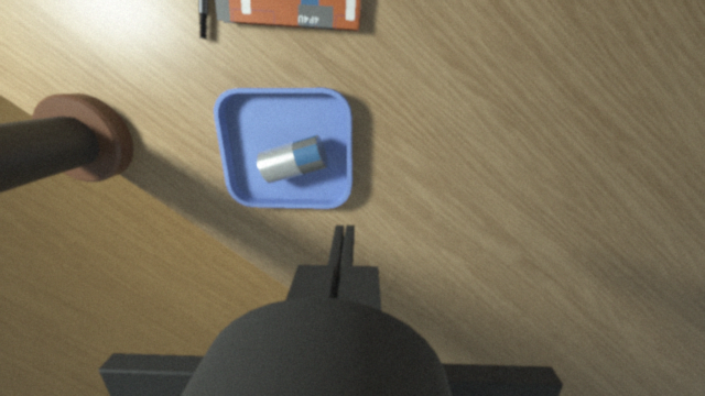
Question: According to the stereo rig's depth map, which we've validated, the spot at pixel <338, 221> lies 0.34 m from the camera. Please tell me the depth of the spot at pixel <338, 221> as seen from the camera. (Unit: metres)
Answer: 0.34 m

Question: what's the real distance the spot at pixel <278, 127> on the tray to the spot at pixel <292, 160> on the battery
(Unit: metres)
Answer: 0.047 m

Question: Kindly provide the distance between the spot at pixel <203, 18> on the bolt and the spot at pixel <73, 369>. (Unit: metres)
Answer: 2.289 m

